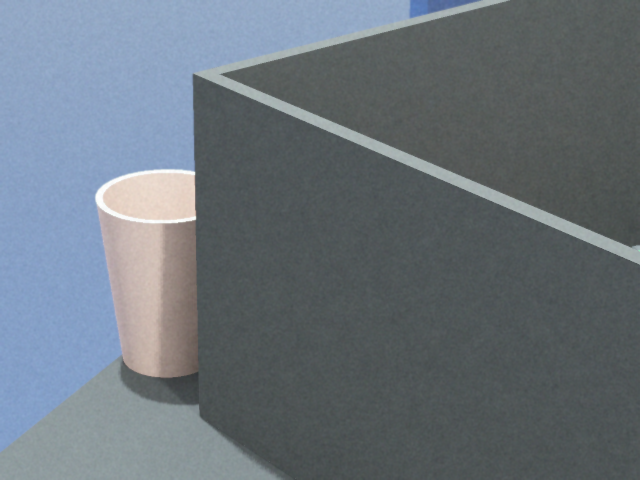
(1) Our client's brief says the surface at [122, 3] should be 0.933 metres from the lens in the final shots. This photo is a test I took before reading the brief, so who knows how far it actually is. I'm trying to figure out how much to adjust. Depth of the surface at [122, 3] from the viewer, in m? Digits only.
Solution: 4.485
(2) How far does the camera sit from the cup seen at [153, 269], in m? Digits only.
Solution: 0.823
